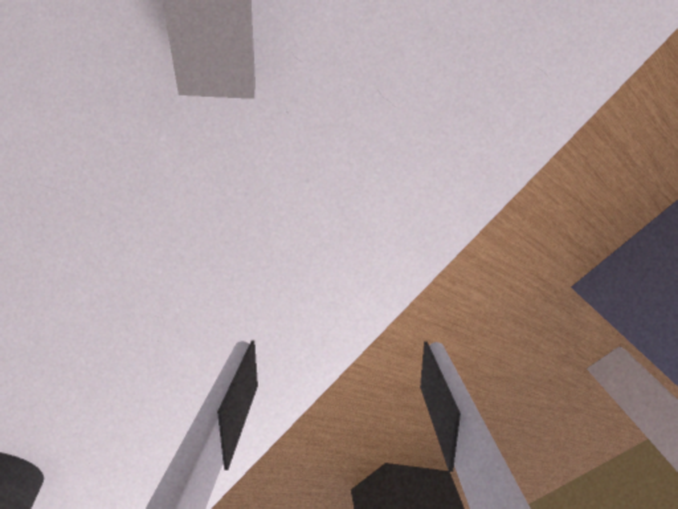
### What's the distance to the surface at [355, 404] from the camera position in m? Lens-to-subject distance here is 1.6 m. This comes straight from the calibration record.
1.6 m

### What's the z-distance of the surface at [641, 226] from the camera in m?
approximately 1.238 m

